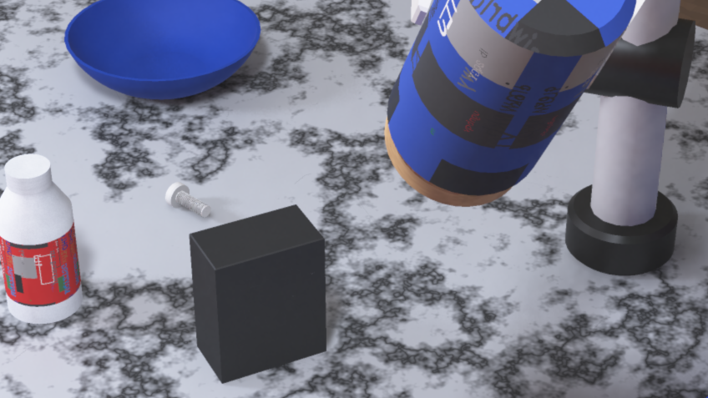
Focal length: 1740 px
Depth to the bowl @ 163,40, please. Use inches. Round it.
60 inches.

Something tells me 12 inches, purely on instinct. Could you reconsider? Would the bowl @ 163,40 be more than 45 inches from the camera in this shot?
Yes.

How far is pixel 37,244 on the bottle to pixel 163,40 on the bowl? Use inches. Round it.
15 inches.

